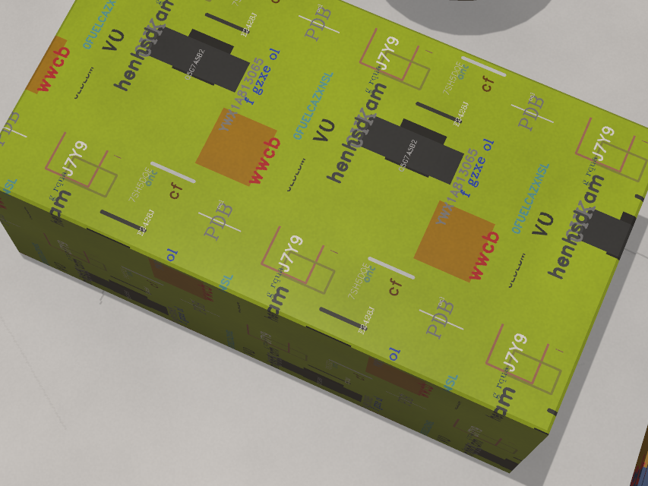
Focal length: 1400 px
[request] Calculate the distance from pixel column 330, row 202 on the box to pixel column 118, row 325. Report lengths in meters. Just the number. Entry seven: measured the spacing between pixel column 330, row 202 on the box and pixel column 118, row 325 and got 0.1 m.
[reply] 0.1
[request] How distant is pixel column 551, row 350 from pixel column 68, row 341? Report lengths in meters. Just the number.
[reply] 0.16
